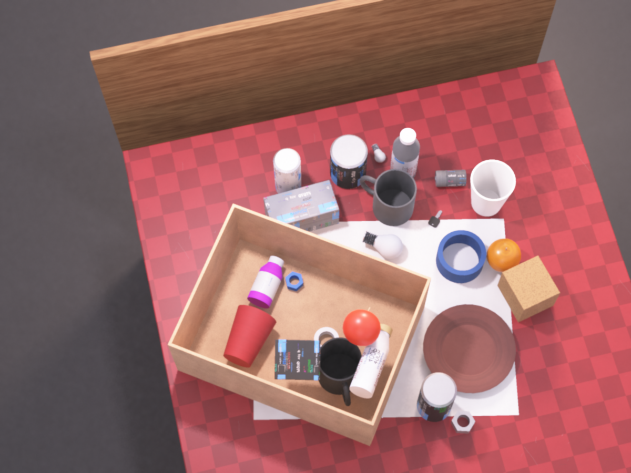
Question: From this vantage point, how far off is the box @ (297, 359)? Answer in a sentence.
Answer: The camera is 237 centimeters from the box @ (297, 359).

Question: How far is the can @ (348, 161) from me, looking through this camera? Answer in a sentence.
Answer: It's 254 centimeters away.

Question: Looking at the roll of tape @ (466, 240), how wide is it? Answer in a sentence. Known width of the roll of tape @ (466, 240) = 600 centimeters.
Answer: About 9 centimeters, going by the photo. Is 600 centimeters a typo?

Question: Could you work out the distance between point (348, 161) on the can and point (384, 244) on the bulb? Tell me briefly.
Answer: Close to 18 centimeters.

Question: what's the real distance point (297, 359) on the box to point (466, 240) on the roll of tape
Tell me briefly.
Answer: About 45 centimeters.

